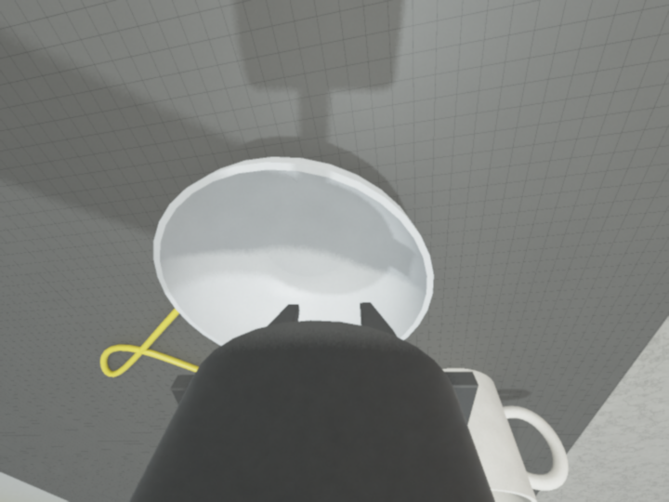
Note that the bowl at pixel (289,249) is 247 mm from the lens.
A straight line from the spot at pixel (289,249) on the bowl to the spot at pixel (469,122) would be 154 mm long.
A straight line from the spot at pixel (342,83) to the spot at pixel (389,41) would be 32 mm long.
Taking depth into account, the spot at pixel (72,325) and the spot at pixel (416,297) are 376 mm apart.
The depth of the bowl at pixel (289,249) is 247 mm.
